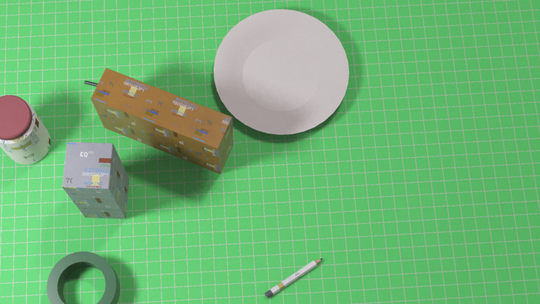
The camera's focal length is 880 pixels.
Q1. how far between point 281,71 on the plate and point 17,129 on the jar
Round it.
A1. ~0.5 m.

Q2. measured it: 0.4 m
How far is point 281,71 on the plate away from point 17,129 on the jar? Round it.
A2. 0.4 m.

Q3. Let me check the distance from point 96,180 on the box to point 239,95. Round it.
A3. ~0.3 m.

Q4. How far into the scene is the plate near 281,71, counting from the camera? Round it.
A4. ~1.3 m.

